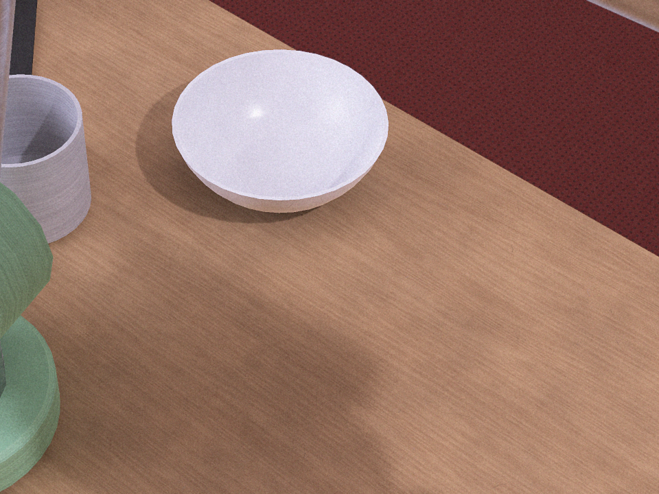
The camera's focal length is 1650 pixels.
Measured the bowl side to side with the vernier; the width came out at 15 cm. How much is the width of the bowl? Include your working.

Physical span = 15.0 cm (your figure)
No estimate is needed, so the answer is 15.0 cm.
